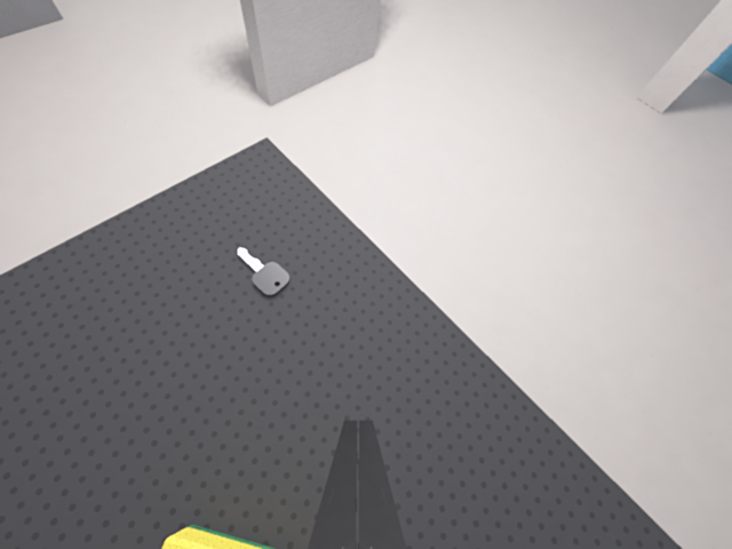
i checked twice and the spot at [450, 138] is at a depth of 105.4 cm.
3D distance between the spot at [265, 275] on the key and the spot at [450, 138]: 99.2 cm
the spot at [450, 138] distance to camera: 105.4 cm
